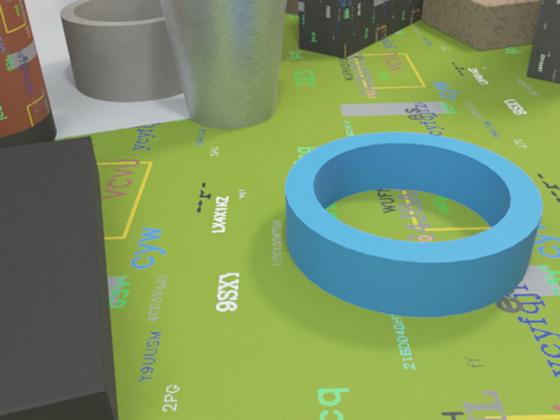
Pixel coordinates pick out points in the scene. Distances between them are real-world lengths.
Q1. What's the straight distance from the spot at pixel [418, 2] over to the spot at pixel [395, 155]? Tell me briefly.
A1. 0.286 meters

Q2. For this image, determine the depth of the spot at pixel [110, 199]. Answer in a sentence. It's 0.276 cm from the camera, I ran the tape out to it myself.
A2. I think there's been a mix-up: it looks like 0.276 meters, not 0.276 cm.

